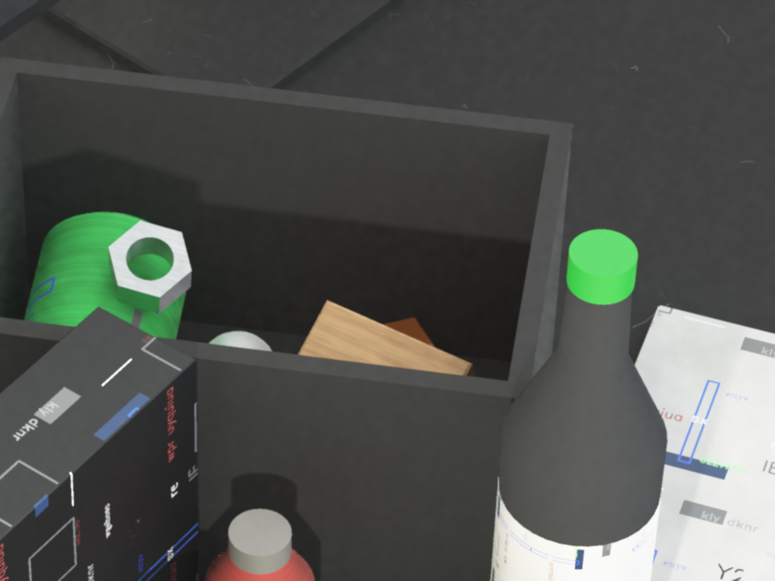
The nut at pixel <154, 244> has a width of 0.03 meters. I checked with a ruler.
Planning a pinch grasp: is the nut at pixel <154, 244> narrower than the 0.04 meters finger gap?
yes
